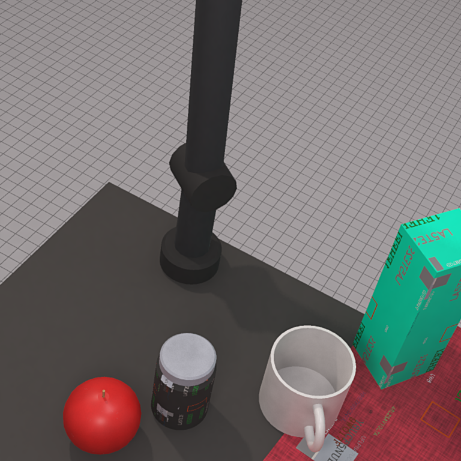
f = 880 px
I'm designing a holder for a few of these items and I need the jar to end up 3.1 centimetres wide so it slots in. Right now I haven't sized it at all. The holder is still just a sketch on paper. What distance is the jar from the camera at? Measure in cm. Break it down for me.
Real size: about 5.8 cm
Edges: (154, 375), (212, 387)
Size in the image = sqrt((212 - 154)^2 + (387 - 375)^2) = 59 px
Distance from the camera = focal length * real size / size in the image = 880 * 5.8 / 59 = 86.5 cm
